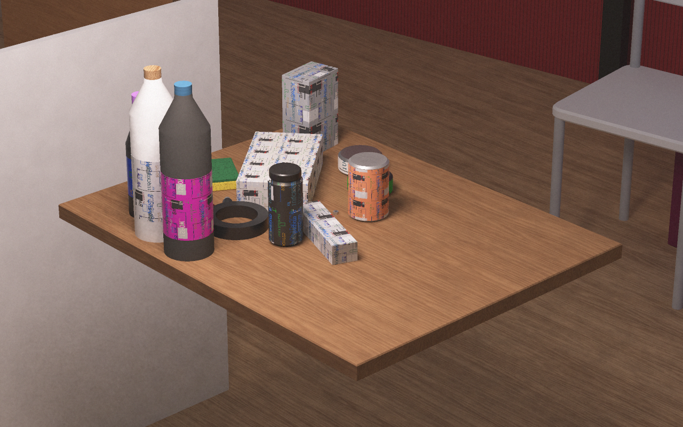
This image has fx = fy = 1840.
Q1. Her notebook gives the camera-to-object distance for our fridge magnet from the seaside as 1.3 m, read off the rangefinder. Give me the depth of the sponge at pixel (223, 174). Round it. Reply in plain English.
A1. I'd estimate 3.5 m.

